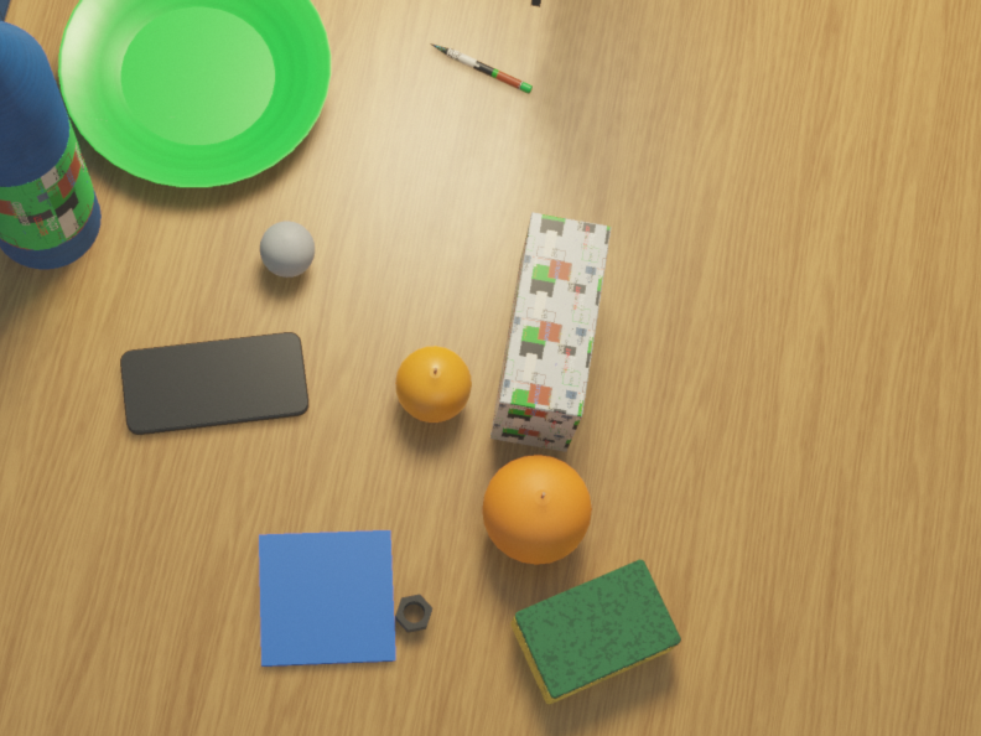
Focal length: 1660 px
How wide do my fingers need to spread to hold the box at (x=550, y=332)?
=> The box at (x=550, y=332): about 6 cm.
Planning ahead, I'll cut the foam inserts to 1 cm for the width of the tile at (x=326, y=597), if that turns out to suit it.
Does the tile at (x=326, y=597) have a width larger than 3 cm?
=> yes
